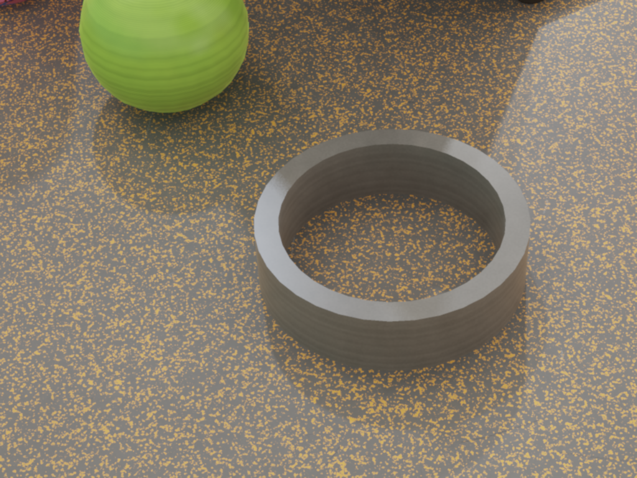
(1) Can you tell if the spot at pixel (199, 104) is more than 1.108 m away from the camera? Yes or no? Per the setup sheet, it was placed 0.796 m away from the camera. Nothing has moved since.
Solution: No
